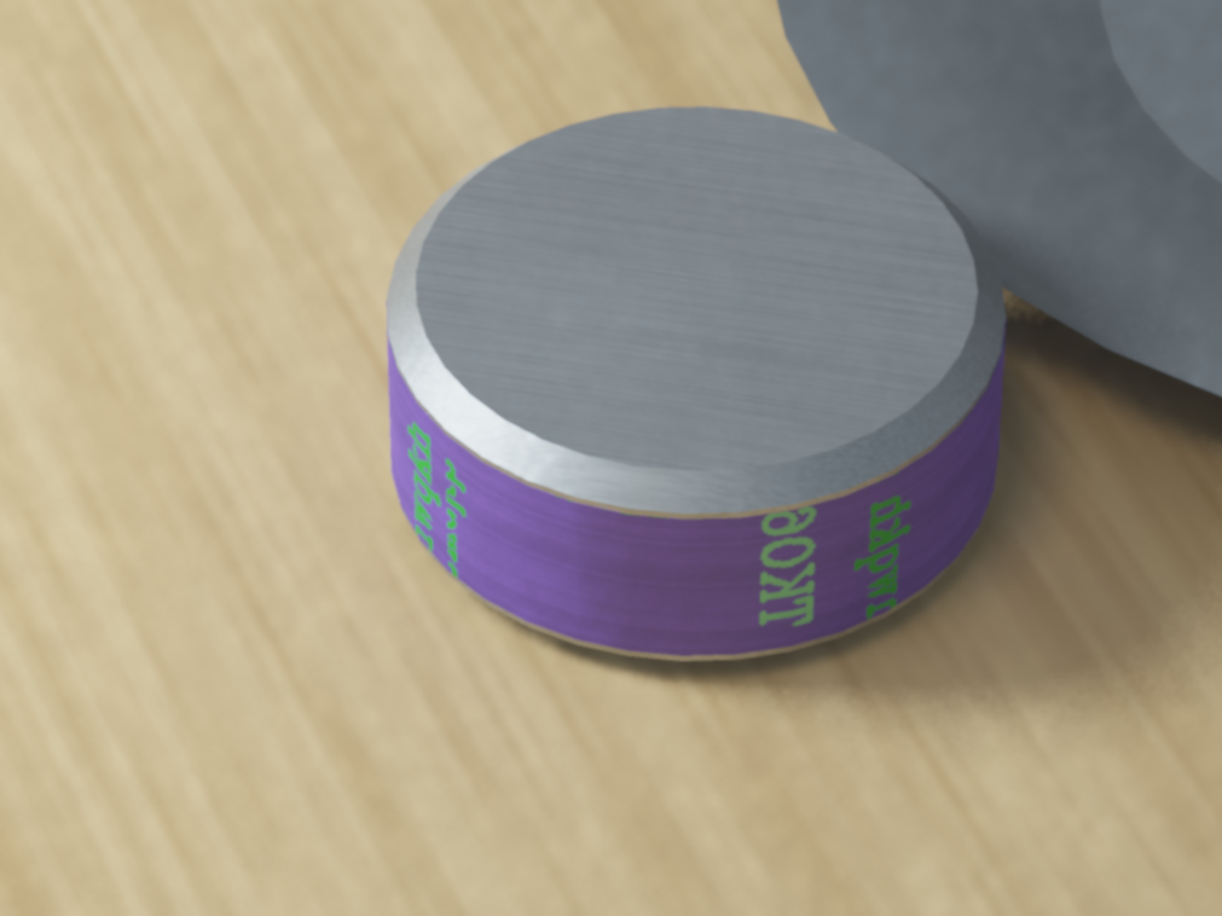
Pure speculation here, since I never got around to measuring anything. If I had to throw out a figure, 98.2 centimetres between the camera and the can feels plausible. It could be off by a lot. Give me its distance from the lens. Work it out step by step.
Real size ~ 8.3 cm
Edges: (388, 384), (1001, 384)
Size in pixels = 1001 - 388 = 613 px
Focal length ~ 6210 px
Distance = focal length * real size / size in pixels = 6210 * 8.3 / 613 = 84.1 cm
